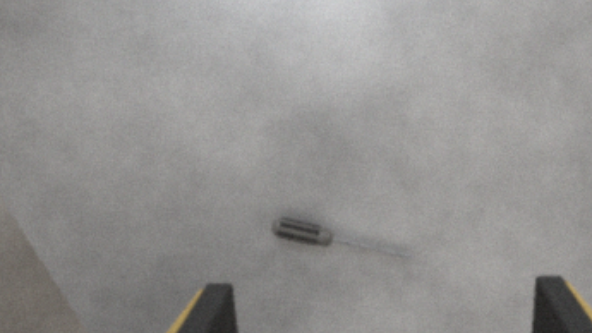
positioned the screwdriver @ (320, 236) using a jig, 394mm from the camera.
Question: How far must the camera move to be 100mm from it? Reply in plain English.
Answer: That would be 294mm.

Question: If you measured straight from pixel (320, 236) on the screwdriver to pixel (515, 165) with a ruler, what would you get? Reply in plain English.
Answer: I get 181mm.

